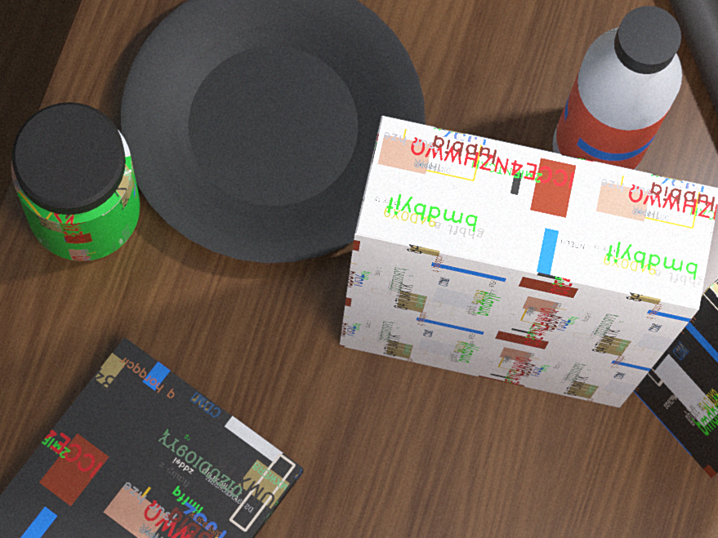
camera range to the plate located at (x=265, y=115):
43.9 inches
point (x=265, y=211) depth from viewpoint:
43.3 inches
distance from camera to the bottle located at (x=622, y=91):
39.2 inches
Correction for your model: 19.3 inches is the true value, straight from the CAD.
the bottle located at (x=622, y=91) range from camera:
19.3 inches
